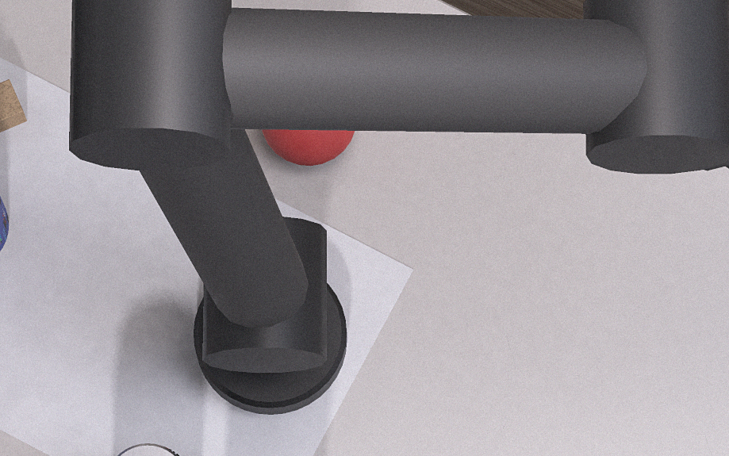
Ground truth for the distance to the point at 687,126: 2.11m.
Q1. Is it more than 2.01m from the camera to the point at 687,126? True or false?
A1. true

